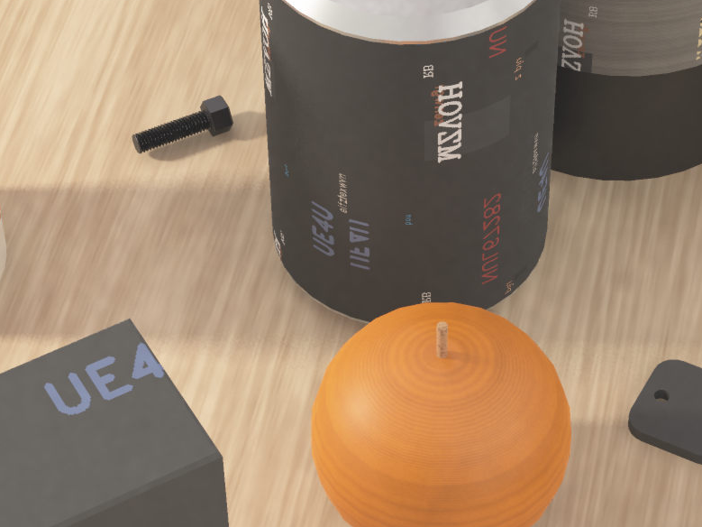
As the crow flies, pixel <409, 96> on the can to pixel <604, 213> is 113mm.
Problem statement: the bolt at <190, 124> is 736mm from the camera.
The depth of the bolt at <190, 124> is 736mm.
